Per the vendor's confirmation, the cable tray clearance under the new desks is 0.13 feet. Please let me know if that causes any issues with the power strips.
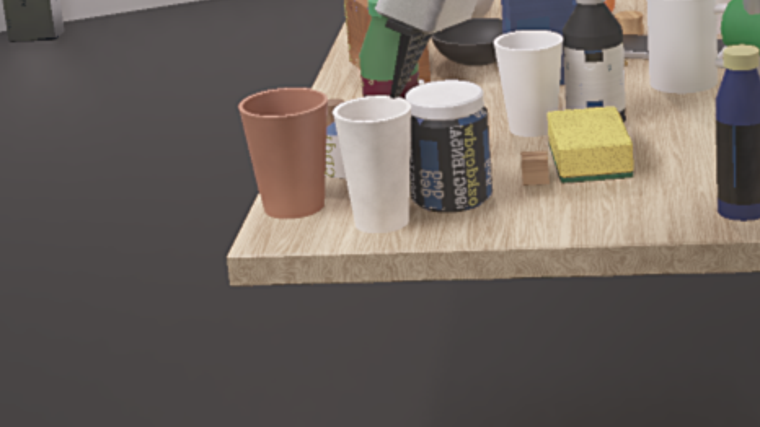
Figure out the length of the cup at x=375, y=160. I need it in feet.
0.4
